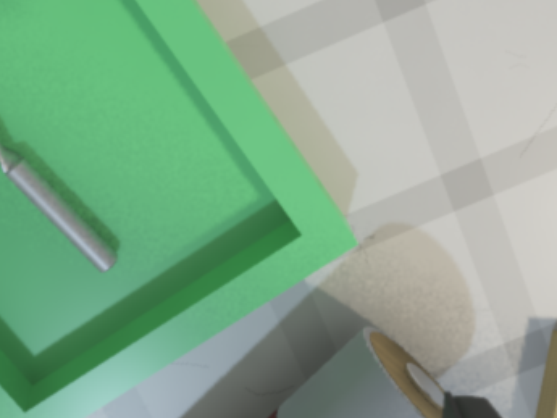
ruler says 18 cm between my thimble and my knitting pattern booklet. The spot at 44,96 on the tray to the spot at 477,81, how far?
8.3 cm
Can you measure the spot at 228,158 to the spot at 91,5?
3.9 cm
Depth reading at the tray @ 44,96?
16.2 cm
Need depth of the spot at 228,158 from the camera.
17 cm
